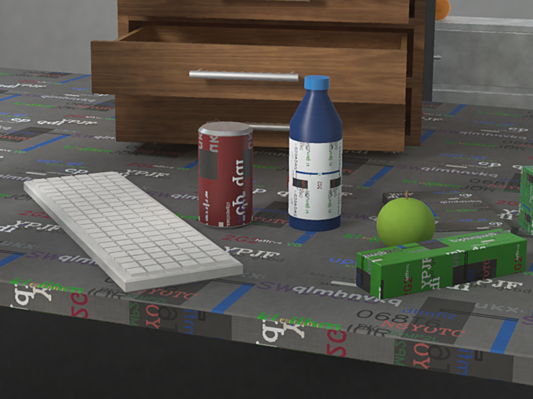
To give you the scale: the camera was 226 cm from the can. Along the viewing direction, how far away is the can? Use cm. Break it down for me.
Distance from the camera ≈ 226.0 cm (as stated)
So the depth is 226.0 cm.
